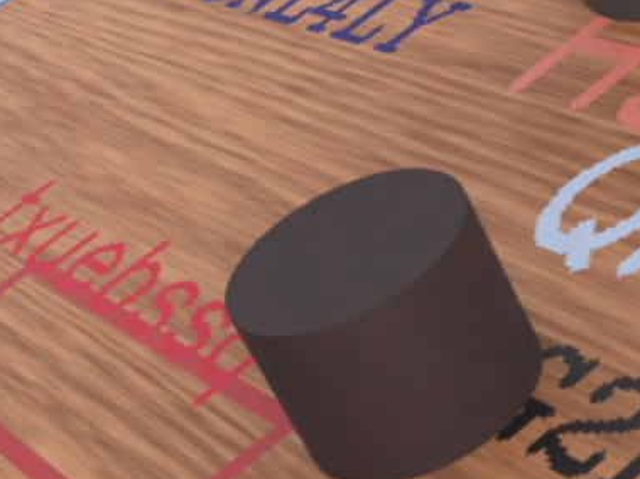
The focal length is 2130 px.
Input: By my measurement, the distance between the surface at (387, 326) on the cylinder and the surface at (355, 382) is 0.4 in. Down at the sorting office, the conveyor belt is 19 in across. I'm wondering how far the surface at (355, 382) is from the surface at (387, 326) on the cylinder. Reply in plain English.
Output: A string stretched from the surface at (387, 326) on the cylinder to the surface at (355, 382) would measure 0.4 in.
